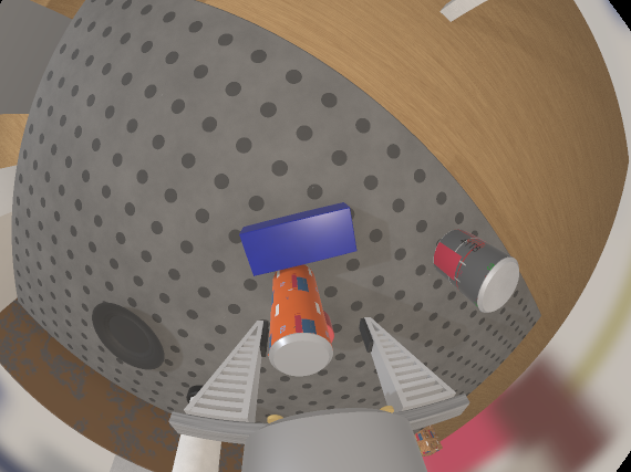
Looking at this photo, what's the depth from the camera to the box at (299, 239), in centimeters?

25.4 cm

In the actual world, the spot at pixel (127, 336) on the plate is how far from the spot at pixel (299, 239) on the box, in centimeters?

35 cm

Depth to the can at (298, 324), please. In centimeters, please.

18.1 cm

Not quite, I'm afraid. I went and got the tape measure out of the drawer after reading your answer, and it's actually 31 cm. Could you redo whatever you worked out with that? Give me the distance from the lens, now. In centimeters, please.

31 cm

